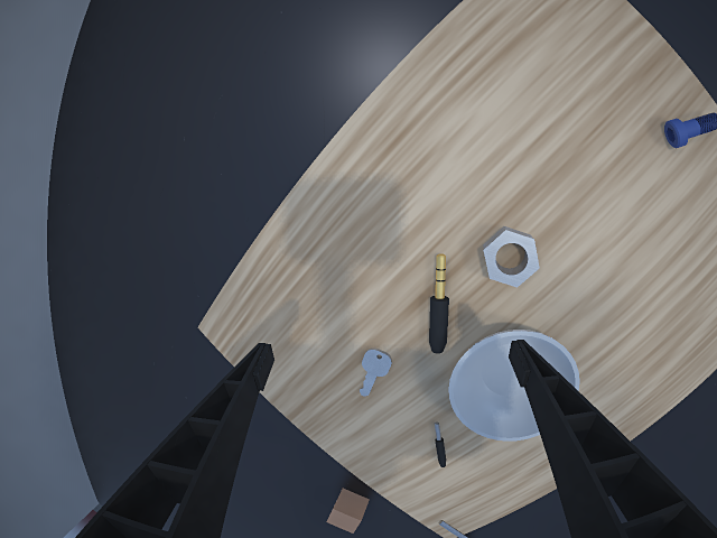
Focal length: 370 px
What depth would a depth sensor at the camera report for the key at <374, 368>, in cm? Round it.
Approximately 27 cm.
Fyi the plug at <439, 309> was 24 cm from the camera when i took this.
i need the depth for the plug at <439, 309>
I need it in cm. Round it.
24 cm.
